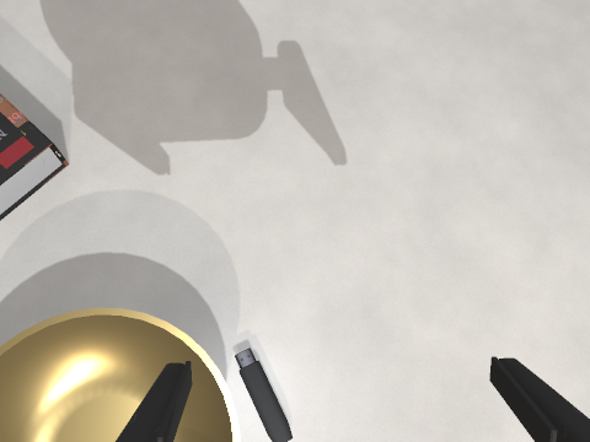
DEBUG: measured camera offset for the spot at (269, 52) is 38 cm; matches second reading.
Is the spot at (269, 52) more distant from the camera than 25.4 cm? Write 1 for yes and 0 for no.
1
